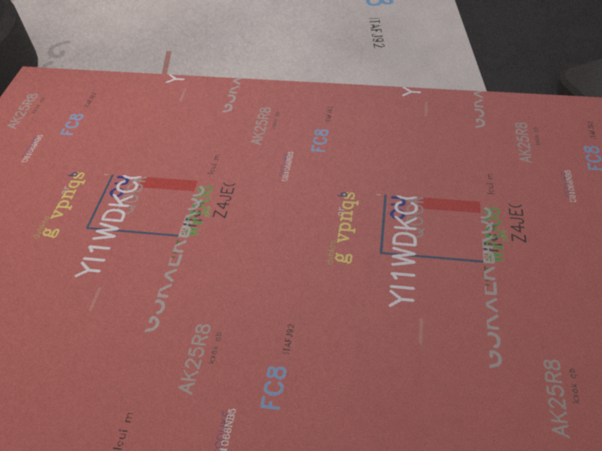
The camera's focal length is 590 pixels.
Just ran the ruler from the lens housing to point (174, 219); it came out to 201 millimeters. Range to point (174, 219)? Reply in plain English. It's 201 millimeters, as stated.
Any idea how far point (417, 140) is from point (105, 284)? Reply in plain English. It comes to 121 millimeters.
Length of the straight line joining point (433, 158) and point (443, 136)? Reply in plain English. I get 13 millimeters.
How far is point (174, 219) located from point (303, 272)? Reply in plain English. 50 millimeters
